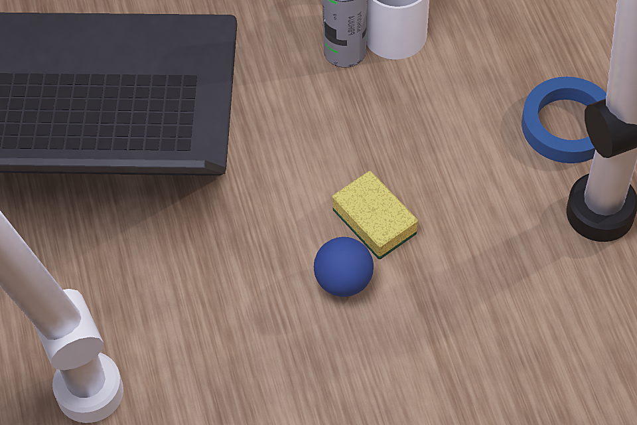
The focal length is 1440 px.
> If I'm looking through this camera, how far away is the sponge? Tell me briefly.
The depth is 5.4 feet.
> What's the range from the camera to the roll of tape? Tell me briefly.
Estimated at 5.6 feet.
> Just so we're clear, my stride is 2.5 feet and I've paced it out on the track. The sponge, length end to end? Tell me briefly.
Around 0.3 feet, longest side.
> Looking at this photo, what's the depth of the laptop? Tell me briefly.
Its depth is about 5.8 feet.
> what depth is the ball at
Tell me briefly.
About 5.1 feet from the camera.
